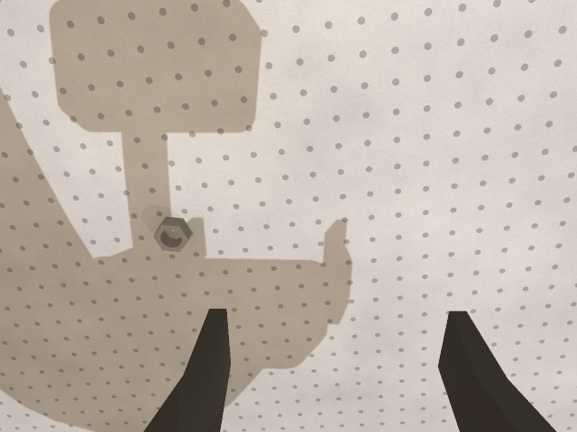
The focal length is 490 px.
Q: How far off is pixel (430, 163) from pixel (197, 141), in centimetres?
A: 9
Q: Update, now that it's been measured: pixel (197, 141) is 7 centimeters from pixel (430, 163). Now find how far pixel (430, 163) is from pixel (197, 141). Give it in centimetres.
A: 7
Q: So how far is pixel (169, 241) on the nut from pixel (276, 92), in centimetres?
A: 6.1
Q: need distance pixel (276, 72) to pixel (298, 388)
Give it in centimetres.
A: 12.7
